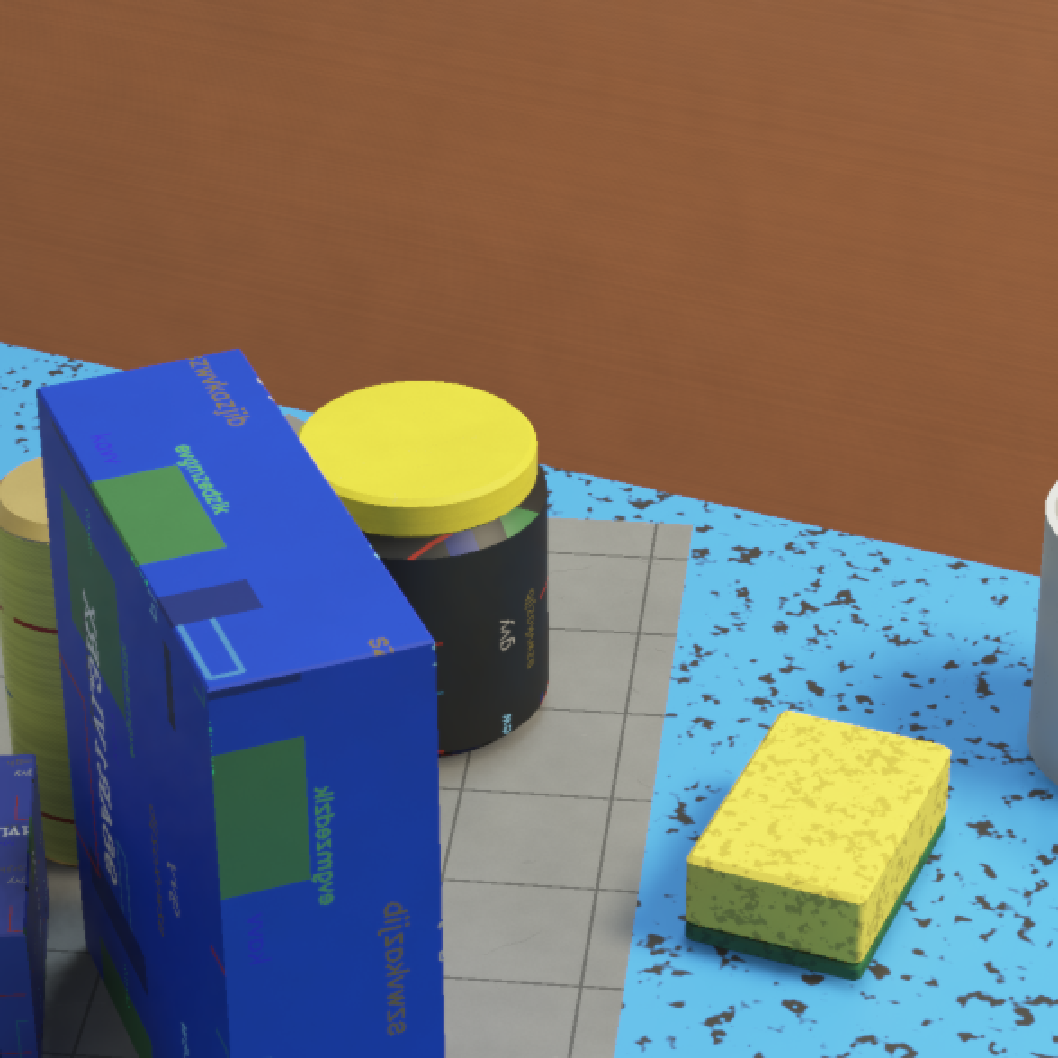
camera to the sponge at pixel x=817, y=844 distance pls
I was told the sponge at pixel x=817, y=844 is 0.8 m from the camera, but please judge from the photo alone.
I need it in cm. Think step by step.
Real span ≈ 7.0 cm
Edges: (713, 817), (921, 868)
Span in the image = √((921 - 713)² + (868 - 817)²) = 214 px
Focal length ≈ 3880 px
Distance = focal length × real span / span in the image = 3880 × 7.0 / 214 = 126.9 cm
